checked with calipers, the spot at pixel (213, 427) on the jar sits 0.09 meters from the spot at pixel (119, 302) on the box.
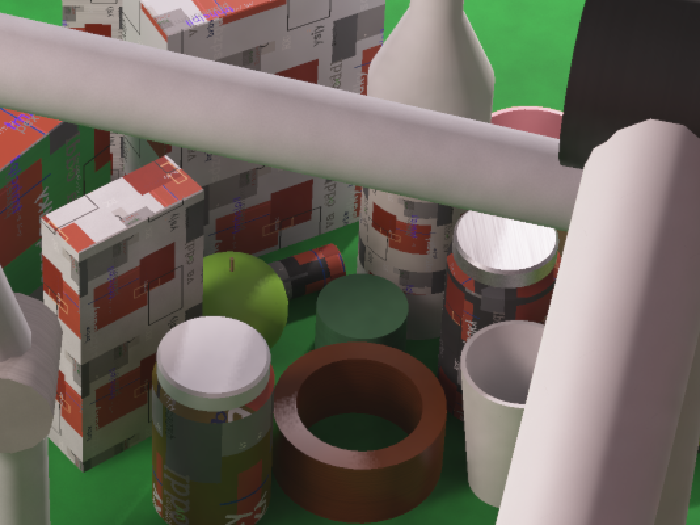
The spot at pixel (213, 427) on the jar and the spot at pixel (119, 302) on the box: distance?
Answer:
0.09 meters
